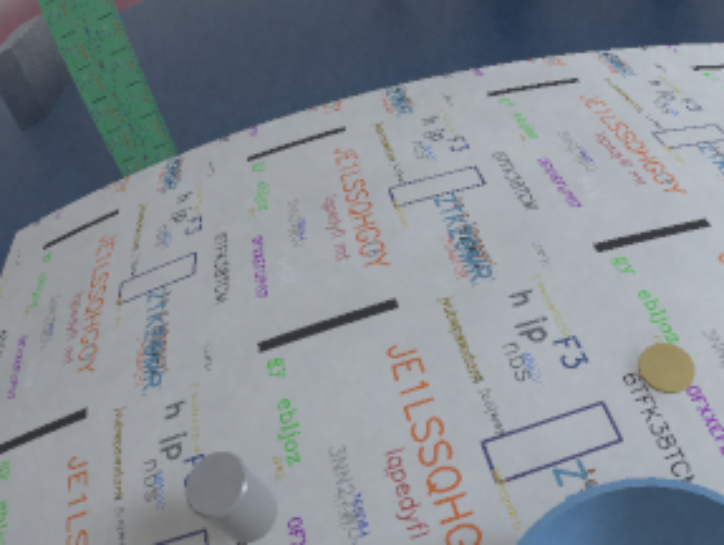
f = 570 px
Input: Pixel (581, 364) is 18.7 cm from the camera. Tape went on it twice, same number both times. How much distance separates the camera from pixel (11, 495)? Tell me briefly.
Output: Pixel (11, 495) is at a depth of 21.1 cm.
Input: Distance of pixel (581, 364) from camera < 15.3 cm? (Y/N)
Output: N
